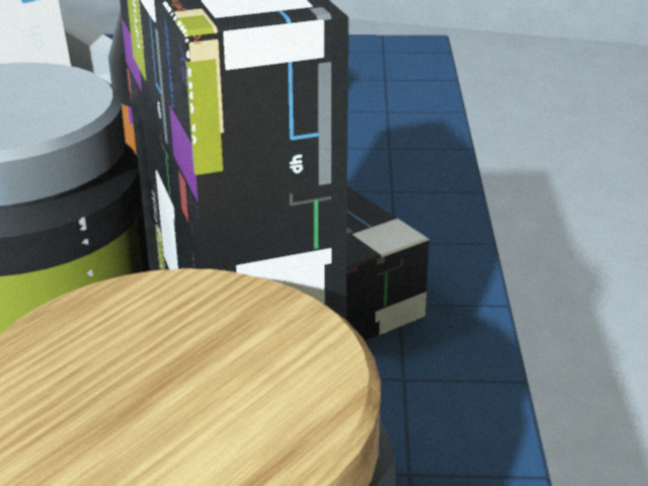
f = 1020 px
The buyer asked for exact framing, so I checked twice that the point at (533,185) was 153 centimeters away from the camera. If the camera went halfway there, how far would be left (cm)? 76.5 centimeters
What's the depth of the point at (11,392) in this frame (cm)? 12.6 centimeters
